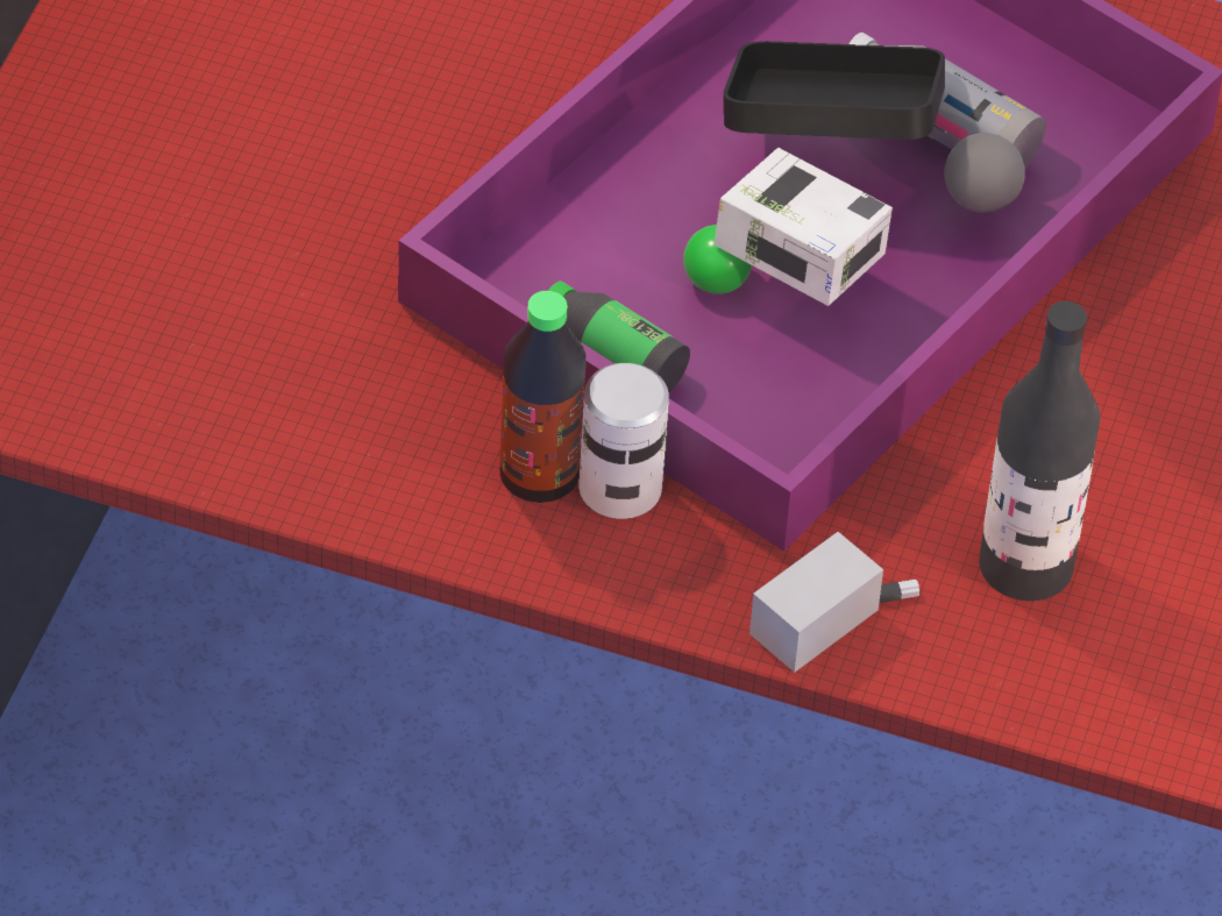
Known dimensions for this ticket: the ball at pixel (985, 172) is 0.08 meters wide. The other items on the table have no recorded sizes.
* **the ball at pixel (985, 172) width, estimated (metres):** 0.08
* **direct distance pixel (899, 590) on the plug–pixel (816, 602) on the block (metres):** 0.11
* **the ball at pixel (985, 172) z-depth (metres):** 5.44
